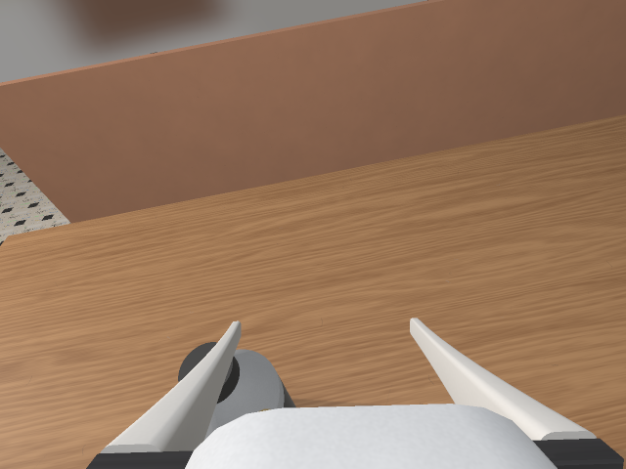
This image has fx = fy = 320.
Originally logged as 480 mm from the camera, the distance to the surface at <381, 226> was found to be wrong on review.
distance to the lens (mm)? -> The depth is 437 mm.
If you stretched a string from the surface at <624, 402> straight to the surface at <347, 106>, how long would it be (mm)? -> It comes to 551 mm.
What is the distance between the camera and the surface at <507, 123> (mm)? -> It's 685 mm away.
